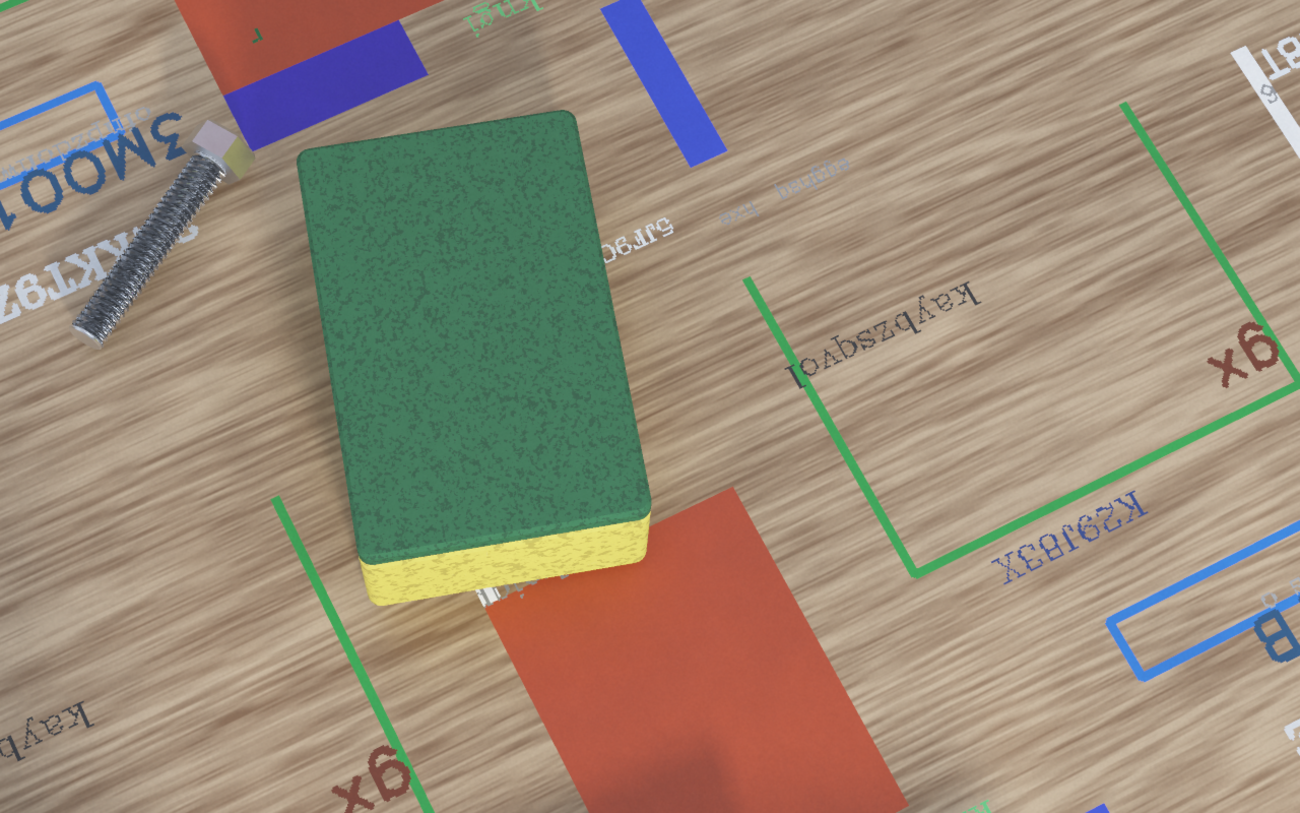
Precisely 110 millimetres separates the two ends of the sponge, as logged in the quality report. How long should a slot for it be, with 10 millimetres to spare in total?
120 millimetres

